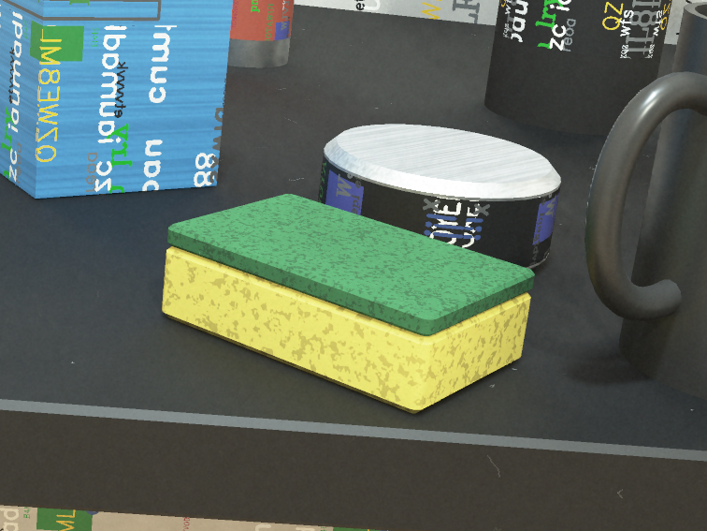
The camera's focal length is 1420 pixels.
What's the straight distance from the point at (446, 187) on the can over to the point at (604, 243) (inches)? 3.7 inches
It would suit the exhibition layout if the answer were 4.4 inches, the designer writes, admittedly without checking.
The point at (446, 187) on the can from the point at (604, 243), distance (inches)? 3.7 inches
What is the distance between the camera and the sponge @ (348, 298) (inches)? 14.9 inches
